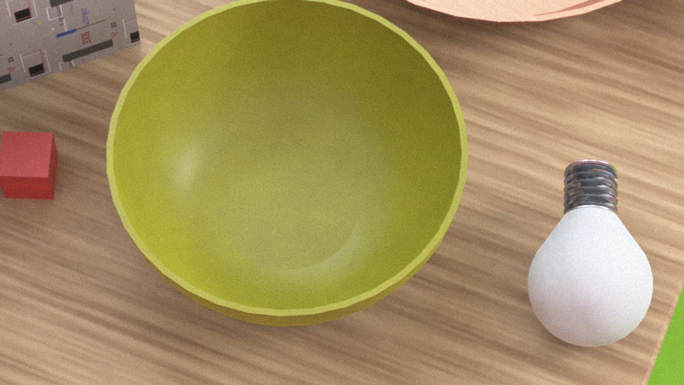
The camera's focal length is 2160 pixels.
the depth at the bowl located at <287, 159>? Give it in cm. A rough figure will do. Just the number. 106
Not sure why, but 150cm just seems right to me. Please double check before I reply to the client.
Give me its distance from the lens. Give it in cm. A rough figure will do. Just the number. 106
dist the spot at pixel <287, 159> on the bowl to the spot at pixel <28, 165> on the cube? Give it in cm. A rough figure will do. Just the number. 13
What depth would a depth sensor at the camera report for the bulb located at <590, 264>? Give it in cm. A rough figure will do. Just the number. 98
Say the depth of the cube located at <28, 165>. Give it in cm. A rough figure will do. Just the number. 104
